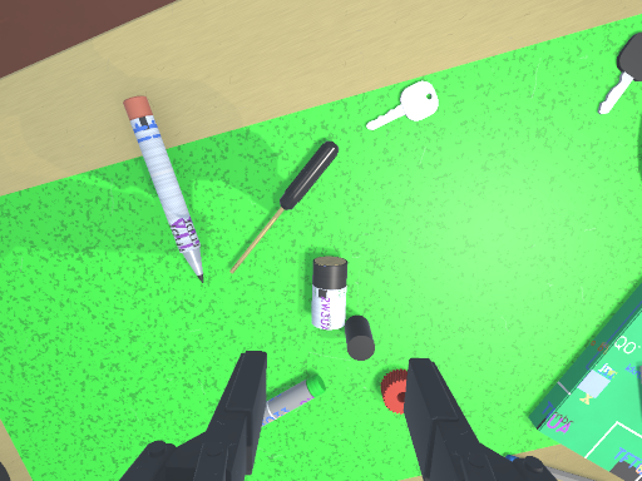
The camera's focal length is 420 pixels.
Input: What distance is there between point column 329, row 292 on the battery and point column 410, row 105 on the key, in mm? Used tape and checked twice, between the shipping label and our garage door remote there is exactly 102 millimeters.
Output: 145
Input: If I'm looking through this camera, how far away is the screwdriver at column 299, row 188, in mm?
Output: 300
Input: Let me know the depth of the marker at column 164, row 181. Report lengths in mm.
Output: 296
